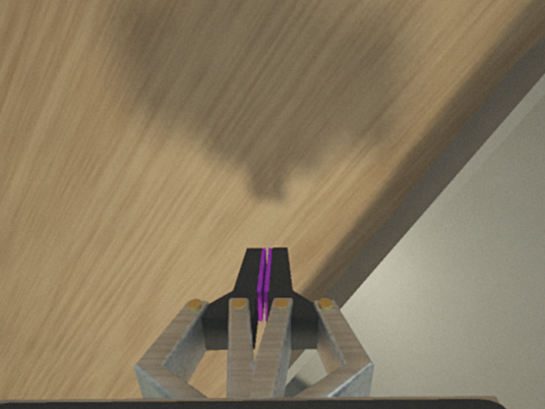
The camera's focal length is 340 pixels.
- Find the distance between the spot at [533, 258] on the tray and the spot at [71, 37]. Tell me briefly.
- Just about 0.259 metres.
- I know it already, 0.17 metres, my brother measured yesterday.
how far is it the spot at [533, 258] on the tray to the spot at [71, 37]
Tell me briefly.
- Using the given value, 0.17 metres.
